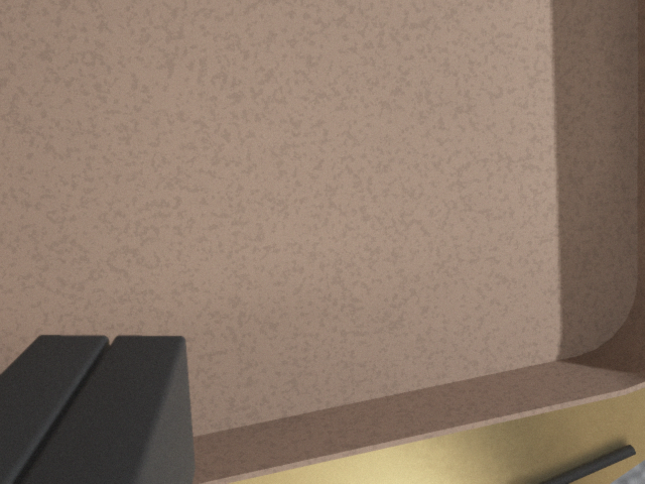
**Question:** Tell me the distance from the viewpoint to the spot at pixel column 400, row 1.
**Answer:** The camera is 19.3 cm from the spot at pixel column 400, row 1.

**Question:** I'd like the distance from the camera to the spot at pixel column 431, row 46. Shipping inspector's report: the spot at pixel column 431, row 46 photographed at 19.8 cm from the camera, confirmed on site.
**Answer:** That's 19.8 cm.

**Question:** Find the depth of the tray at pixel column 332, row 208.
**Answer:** 20.4 cm from the camera.

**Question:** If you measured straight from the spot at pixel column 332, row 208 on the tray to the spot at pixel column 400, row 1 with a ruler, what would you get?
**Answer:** 7.1 cm

